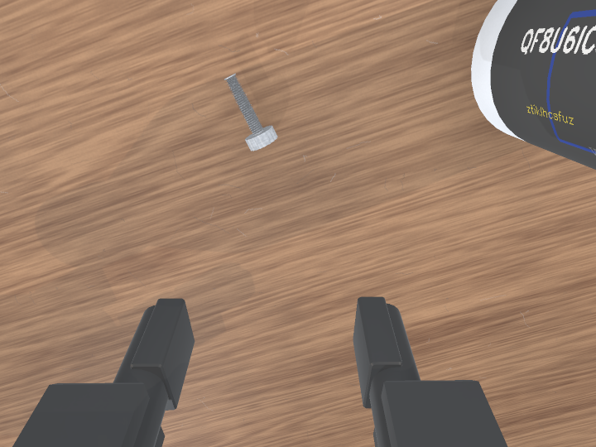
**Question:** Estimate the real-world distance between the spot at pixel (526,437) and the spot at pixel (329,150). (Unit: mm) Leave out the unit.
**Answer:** 232

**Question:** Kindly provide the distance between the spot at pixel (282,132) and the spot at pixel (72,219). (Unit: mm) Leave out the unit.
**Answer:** 100

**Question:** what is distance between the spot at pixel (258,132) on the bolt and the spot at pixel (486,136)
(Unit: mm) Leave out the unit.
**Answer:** 94

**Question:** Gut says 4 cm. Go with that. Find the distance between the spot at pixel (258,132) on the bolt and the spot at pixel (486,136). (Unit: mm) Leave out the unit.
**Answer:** 94

